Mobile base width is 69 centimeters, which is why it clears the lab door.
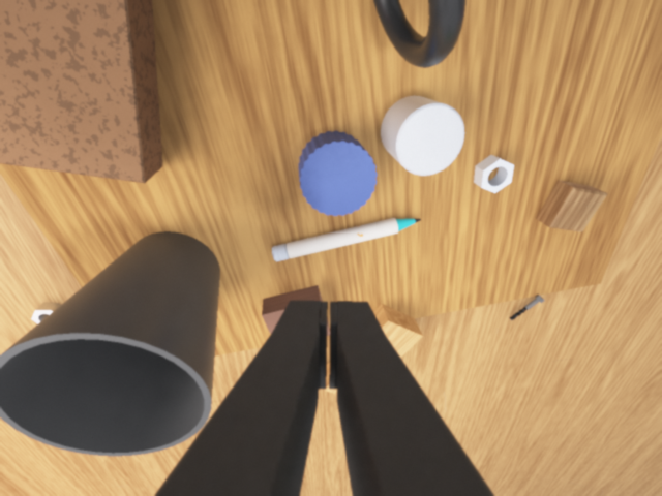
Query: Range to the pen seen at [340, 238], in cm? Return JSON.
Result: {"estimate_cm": 20.8}
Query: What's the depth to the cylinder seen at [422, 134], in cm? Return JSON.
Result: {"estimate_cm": 15.6}
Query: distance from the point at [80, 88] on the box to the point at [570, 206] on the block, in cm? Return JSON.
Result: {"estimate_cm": 27.4}
